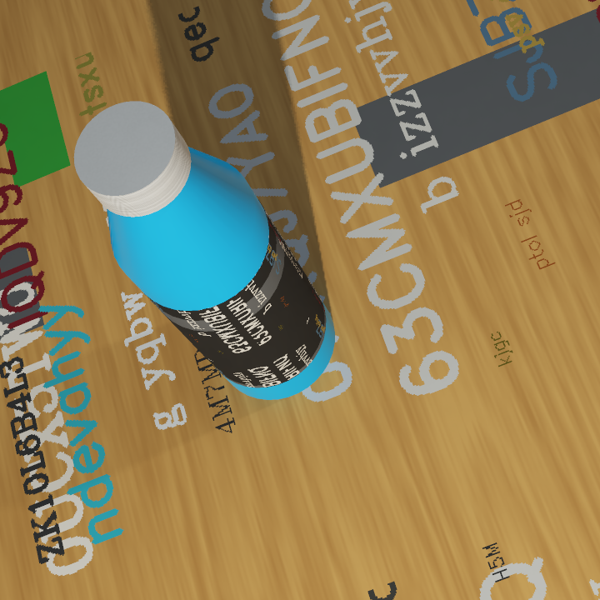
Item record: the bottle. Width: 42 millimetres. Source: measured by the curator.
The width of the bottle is 42 millimetres.
